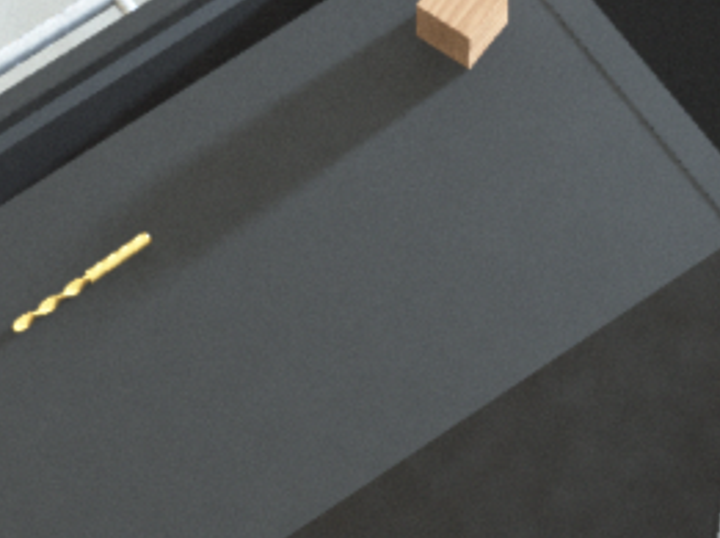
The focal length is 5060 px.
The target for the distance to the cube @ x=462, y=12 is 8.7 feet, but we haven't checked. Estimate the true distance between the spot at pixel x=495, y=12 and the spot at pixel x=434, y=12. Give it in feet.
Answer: Approximately 0.1 feet.
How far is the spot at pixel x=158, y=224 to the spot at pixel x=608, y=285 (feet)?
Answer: Around 0.7 feet, point to point.
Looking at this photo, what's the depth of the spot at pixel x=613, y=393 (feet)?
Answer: The depth is 7.8 feet.
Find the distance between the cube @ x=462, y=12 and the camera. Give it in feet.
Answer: About 7.6 feet from the camera.
